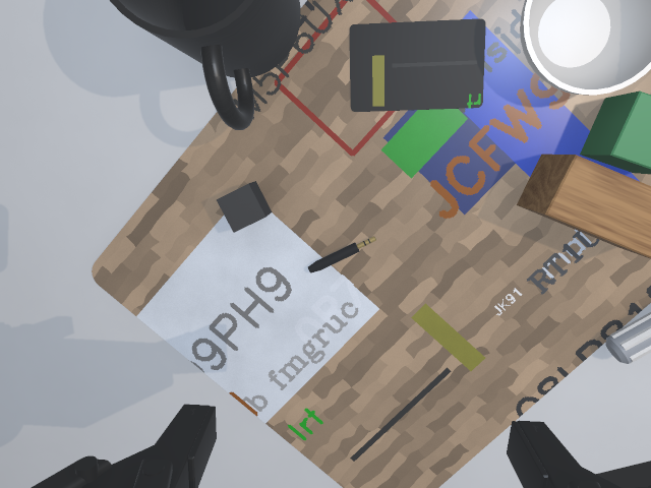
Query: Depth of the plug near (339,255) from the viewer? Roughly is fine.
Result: It's about 32 cm away.
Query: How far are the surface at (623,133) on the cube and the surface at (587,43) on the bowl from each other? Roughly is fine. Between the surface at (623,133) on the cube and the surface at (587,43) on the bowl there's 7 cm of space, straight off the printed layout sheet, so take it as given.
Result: I get 7 cm.
